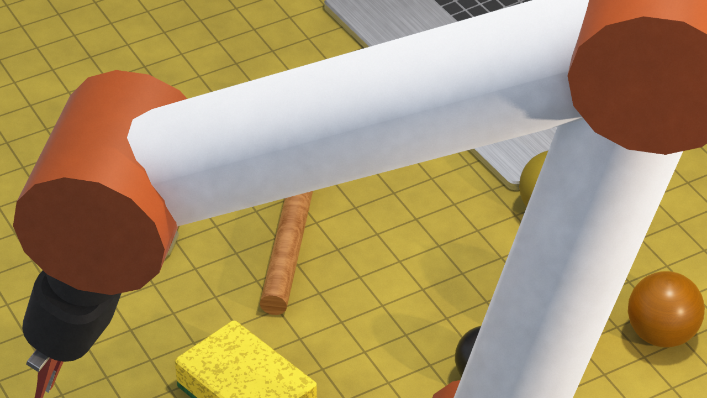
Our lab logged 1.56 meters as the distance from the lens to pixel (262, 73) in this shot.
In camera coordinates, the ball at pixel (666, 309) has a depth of 1.31 meters.
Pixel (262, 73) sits 1.56 meters from the camera.
